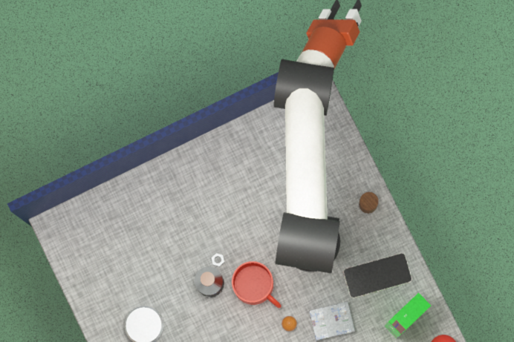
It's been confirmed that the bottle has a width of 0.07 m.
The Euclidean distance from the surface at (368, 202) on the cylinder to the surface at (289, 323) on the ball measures 0.33 m.
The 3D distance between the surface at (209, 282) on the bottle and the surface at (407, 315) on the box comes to 0.45 m.
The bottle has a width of 0.07 m.
